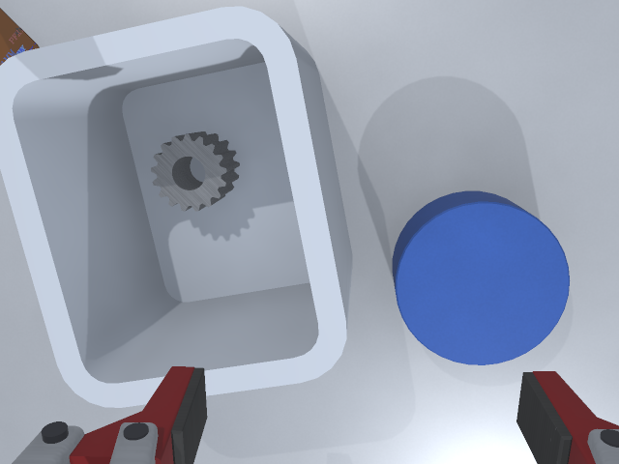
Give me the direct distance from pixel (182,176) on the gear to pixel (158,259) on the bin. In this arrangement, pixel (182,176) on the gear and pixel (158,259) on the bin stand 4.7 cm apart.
4.7 cm
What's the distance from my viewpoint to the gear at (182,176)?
about 26 cm
